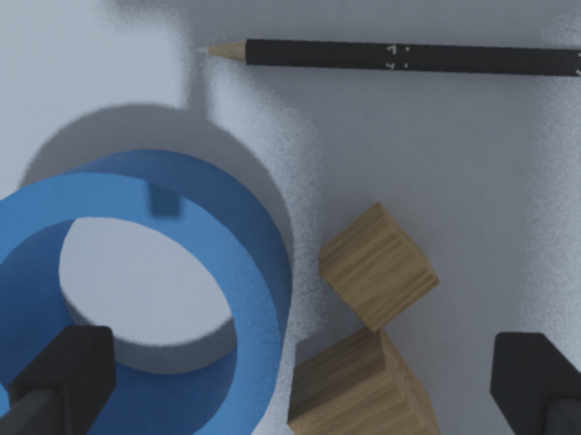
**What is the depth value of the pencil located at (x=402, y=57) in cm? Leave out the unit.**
17.8

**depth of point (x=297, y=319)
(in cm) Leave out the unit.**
21.1

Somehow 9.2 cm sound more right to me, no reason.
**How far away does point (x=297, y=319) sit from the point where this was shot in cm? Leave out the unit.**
21.1

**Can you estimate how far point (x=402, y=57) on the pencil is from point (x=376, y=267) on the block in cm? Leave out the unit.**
6.7

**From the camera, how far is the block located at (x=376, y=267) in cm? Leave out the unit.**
17.5

